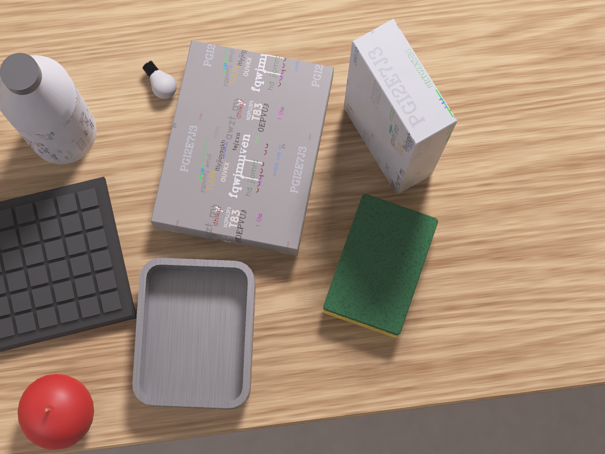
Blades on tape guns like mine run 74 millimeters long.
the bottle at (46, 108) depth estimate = 957 millimeters.
